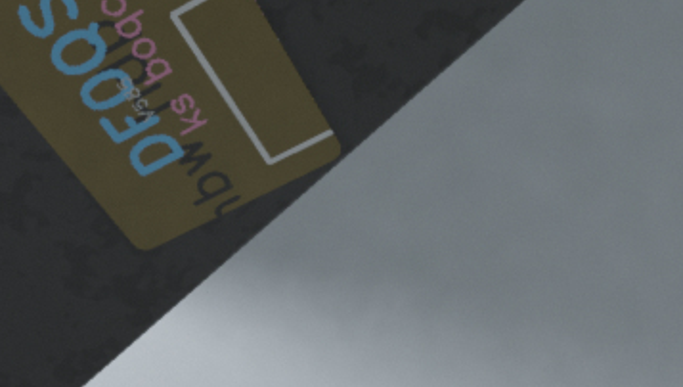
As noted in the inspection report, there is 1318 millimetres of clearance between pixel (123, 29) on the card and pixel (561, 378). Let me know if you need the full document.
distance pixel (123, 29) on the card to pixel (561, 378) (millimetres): 1318
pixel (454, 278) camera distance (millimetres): 1306
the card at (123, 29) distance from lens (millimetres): 232
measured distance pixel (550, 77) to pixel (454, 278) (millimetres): 306
